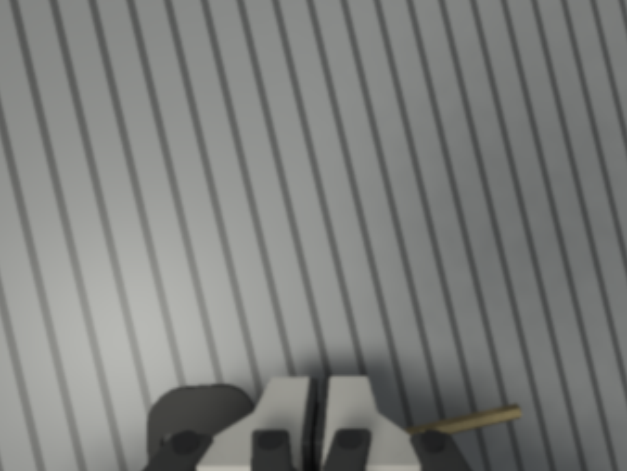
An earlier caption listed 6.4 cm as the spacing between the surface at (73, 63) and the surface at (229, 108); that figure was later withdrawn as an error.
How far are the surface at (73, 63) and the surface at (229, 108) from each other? Taking depth into account, the surface at (73, 63) and the surface at (229, 108) are 3.7 cm apart.
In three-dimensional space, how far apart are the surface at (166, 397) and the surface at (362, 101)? Going straight from the surface at (166, 397) to the surface at (362, 101) covers 8.6 cm.
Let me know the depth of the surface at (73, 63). Relative to the camera, the surface at (73, 63) sits at a depth of 14.9 cm.
